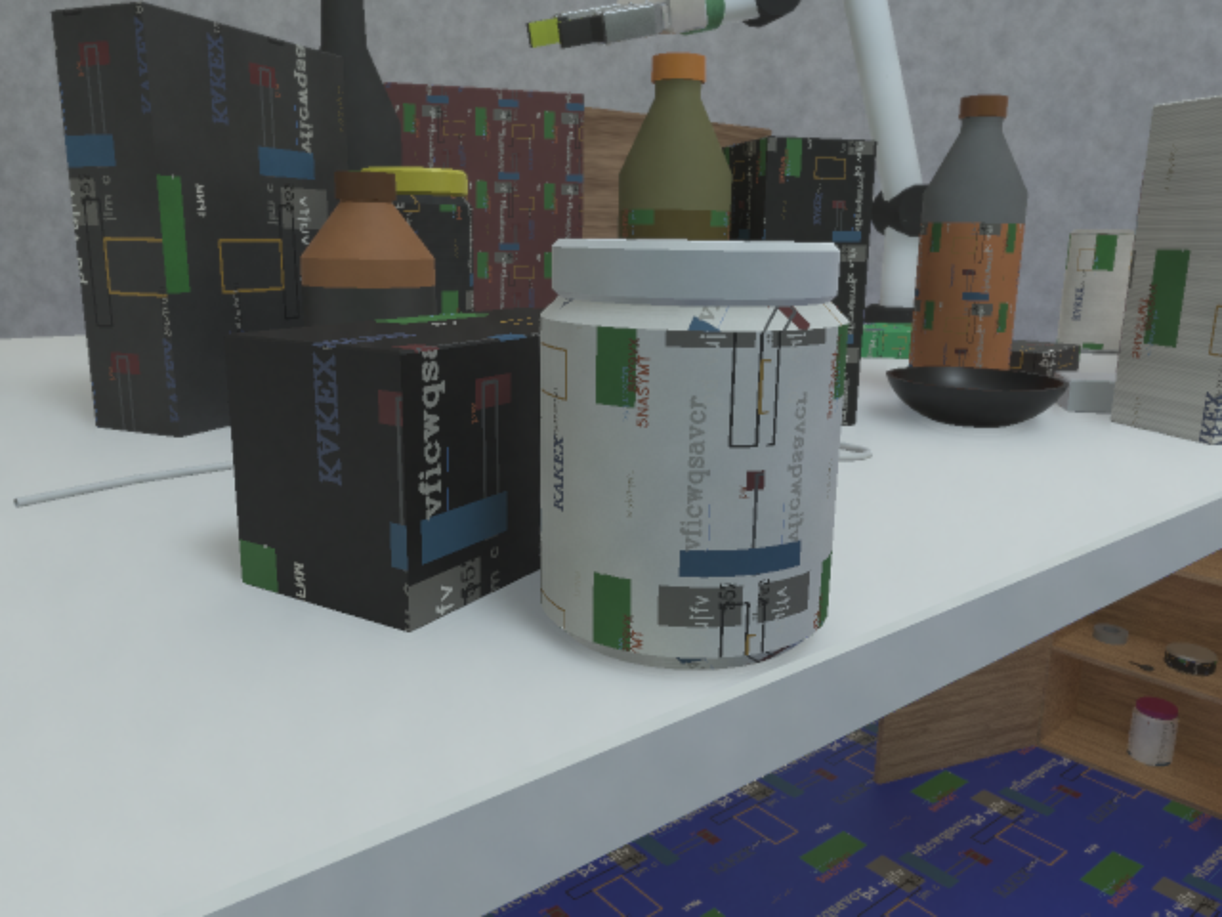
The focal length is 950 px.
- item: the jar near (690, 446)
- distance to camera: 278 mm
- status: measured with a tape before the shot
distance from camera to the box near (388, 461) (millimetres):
315
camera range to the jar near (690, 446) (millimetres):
278
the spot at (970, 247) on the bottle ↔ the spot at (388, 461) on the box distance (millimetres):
607
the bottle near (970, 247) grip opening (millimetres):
80
